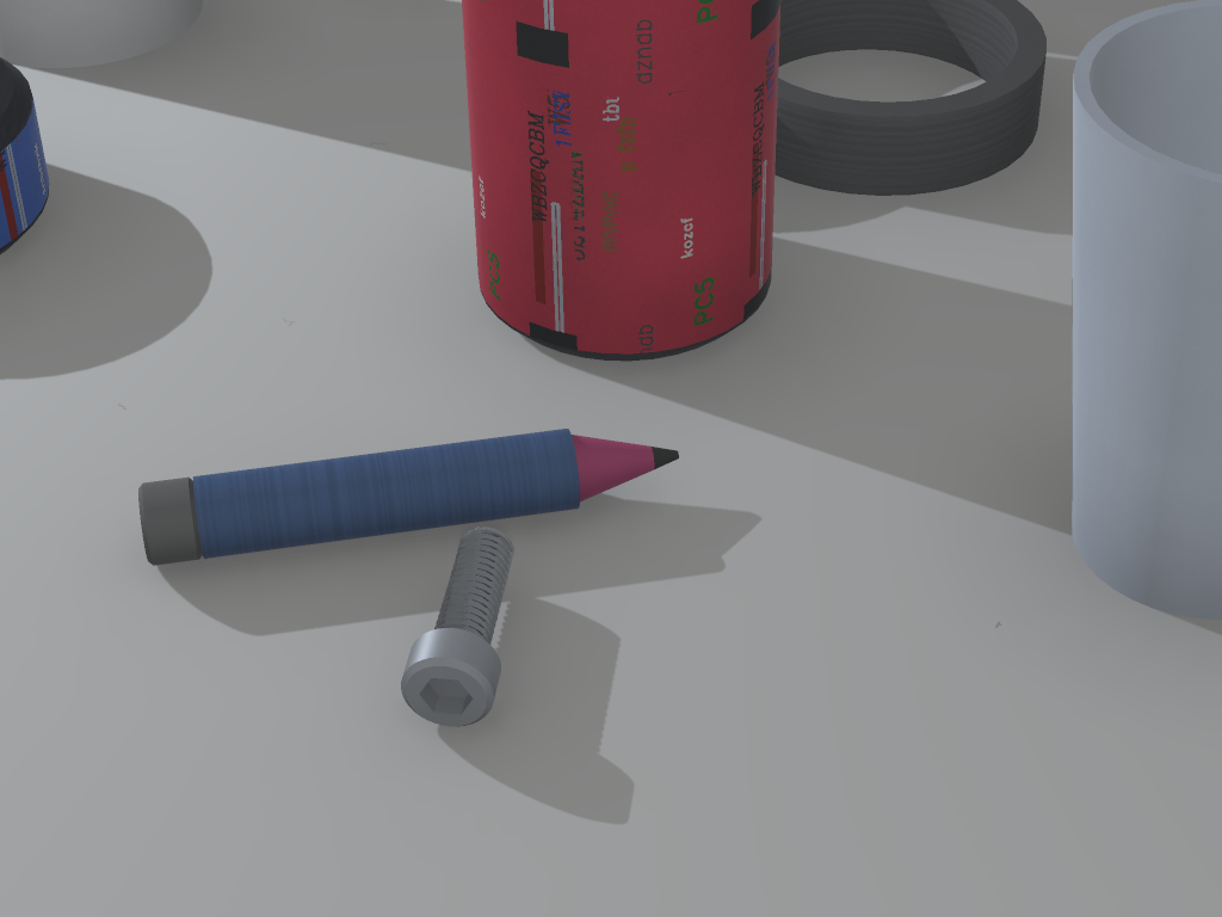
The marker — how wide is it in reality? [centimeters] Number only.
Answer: 1.8
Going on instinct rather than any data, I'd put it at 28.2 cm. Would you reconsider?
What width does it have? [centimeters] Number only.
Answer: 1.8
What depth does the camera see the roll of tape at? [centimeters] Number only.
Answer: 59.5
